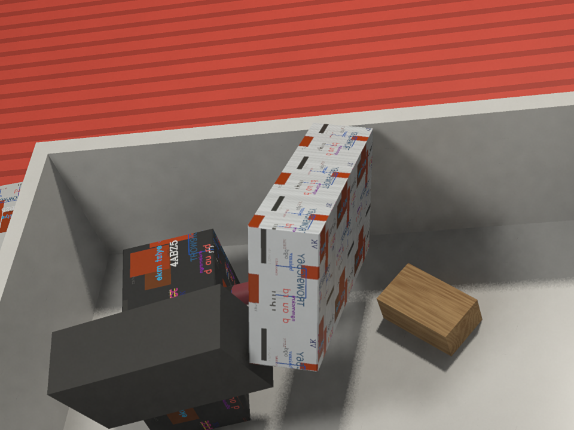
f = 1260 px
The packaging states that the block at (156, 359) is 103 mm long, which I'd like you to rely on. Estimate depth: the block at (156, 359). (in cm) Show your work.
Real size ≈ 10.3 cm (as stated)
Edges: (48, 386), (248, 335)
Size in pixels = √((248 − 48)² + (386 − 335)²) = 206 px
Distance = focal length × real size ÷ size in pixels = 1260 × 10.3 ÷ 206 = 63.0 cm
